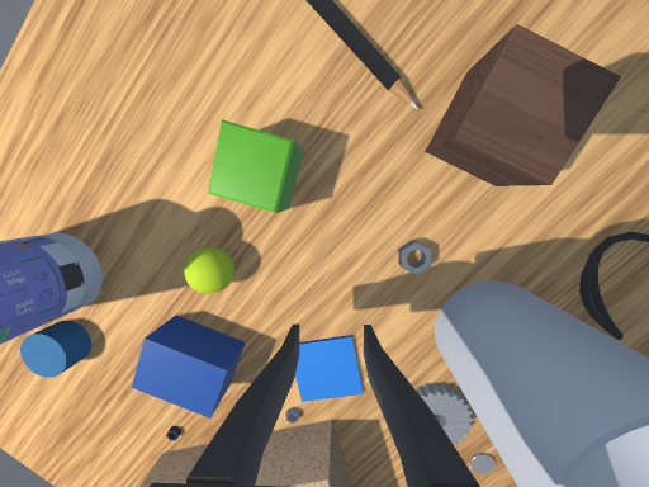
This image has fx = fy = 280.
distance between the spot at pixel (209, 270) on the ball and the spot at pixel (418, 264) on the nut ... 5.4in.
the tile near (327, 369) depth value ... 8.3in.
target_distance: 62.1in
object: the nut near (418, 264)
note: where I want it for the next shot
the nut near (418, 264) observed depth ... 7.4in.
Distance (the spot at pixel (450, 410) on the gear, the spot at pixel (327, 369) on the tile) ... 3.7in.
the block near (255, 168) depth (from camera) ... 5.8in.
